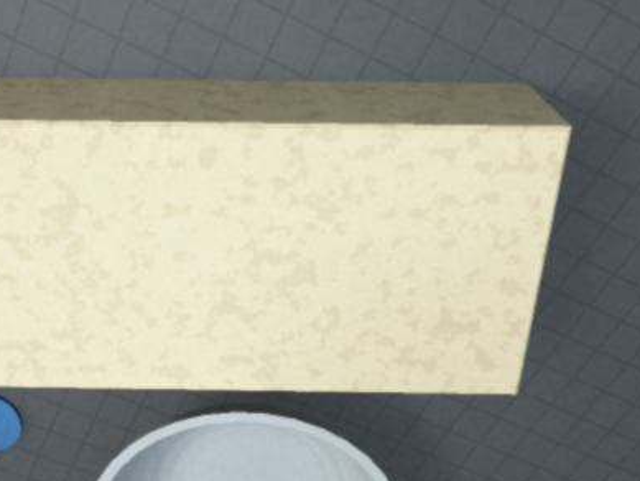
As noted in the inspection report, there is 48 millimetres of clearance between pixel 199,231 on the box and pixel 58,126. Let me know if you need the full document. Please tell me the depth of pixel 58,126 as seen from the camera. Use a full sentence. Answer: The depth of pixel 58,126 is 203 millimetres.
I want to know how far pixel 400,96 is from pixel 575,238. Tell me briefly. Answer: Straight-line distance, pixel 400,96 to pixel 575,238: 89 millimetres.
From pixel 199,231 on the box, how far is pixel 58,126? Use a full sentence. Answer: From pixel 199,231 on the box to pixel 58,126 it is 48 millimetres.
